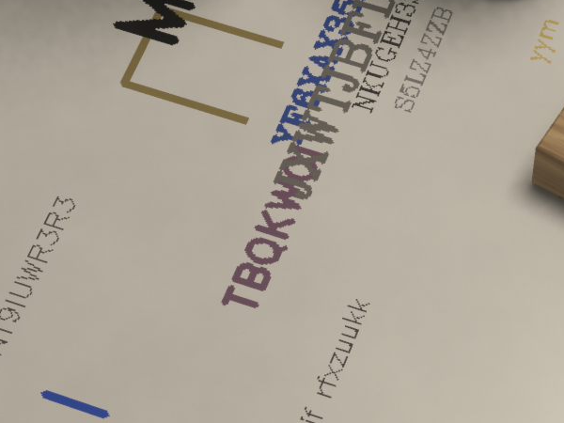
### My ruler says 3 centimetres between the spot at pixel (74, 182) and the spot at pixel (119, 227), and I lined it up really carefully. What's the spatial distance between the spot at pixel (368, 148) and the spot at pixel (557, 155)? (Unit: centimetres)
8.6

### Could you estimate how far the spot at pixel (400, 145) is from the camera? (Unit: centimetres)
89.4

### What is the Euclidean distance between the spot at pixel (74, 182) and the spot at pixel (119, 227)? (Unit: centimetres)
3

